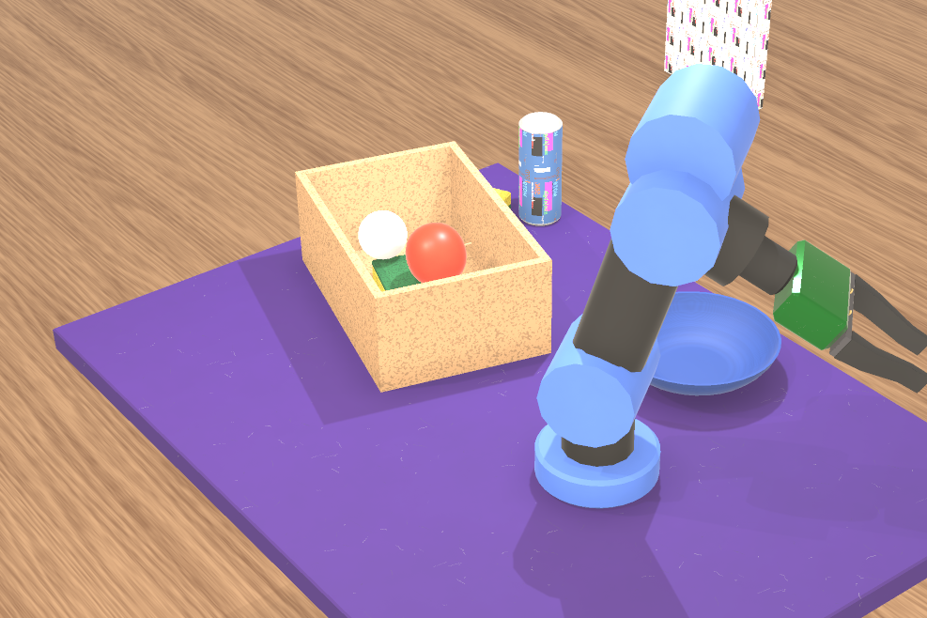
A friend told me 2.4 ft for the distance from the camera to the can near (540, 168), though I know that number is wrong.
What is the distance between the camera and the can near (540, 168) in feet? 7
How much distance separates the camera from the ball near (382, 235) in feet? 6.6
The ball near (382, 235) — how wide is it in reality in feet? 0.2
